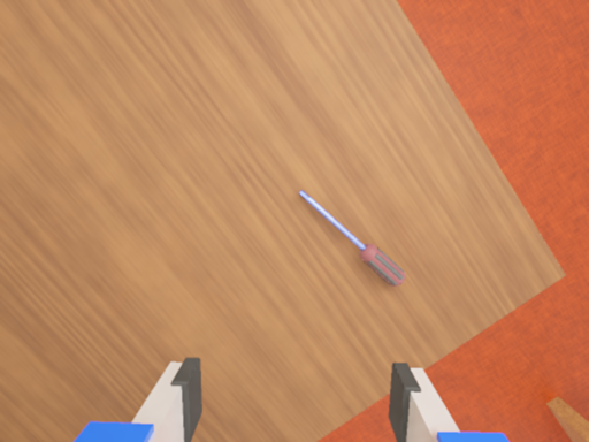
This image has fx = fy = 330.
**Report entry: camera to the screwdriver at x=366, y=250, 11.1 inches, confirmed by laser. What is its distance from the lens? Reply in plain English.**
The depth is 11.1 inches.

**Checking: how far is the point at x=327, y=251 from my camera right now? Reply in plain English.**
It's 11.7 inches away.

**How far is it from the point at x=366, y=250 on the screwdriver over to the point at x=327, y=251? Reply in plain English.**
It comes to 1.4 inches.

